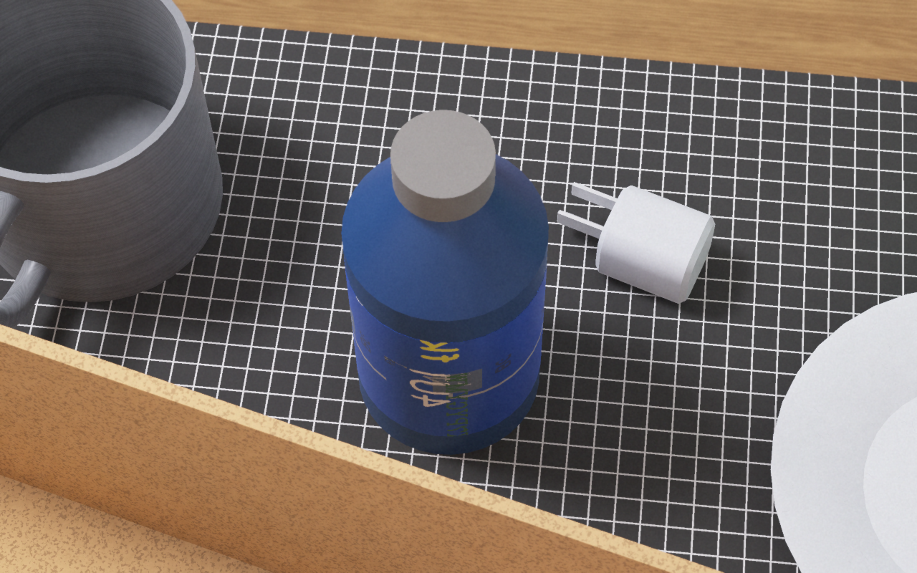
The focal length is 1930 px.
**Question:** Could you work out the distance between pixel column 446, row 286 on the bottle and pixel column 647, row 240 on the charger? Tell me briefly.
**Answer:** 4.7 inches or so.

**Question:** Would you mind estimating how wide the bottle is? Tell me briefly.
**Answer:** Just about 2.4 inches.

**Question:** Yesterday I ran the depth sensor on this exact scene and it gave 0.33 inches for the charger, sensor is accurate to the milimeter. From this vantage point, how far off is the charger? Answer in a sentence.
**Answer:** Roughly 26.2 inches. The 0.33 inches figure must have the wrong number or unit.

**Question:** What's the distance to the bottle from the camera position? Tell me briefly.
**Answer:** Maybe 22.3 inches.

